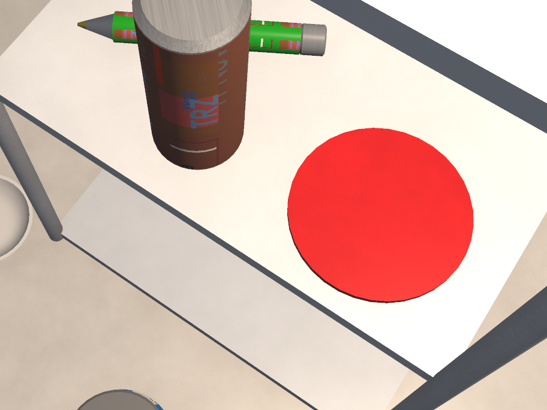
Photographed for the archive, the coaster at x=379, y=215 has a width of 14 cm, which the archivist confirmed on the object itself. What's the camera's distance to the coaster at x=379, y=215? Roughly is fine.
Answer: 66 cm
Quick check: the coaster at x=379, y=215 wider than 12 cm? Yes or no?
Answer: yes
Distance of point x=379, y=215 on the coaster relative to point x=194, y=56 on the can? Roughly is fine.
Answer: 22 cm
